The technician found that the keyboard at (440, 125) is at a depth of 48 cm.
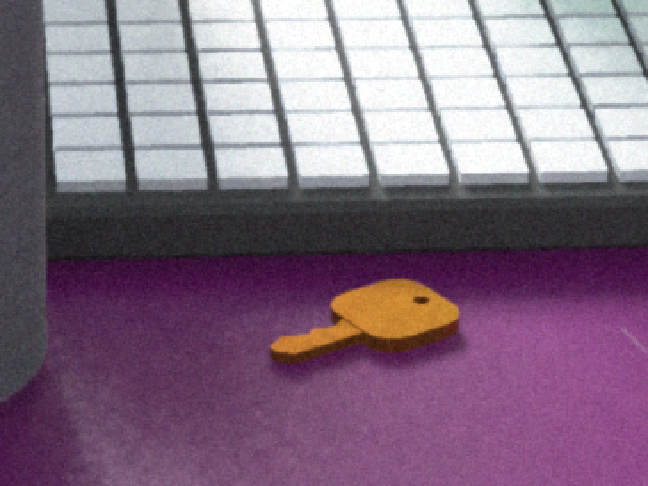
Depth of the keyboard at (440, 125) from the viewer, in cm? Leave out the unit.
48
